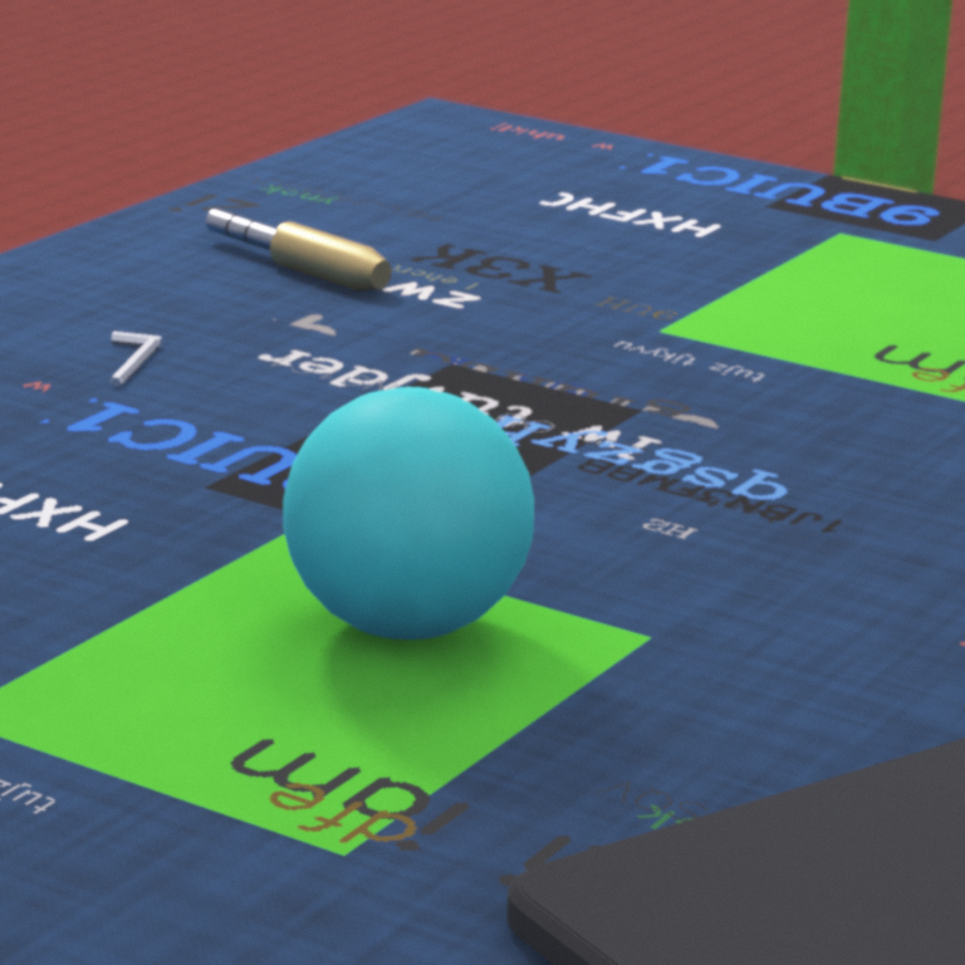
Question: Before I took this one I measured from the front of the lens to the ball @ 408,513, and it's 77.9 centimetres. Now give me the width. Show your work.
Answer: Distance from the camera = 77.9 cm (from the question)
Edge pixels: (320, 601), (497, 425)
Size in the image = √((497 − 320)² + (601 − 425)²) = 250 px
Focal length ≈ 2980 px
True size = distance from the camera × size in the image / focal length = 77.9 × 250 / 2980 = 6.5 cm
